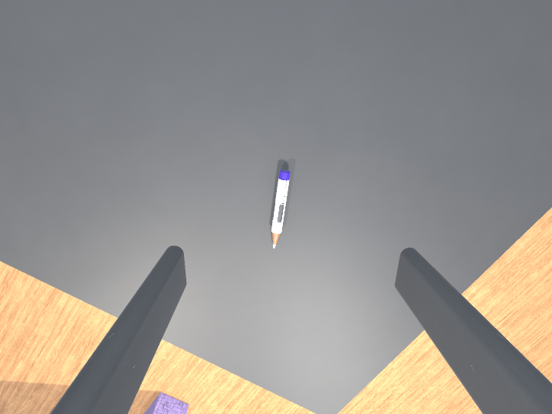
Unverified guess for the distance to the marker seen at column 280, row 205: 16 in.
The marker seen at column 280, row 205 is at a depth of 13.7 in.
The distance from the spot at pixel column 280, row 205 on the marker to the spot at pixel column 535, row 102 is 12.5 in.
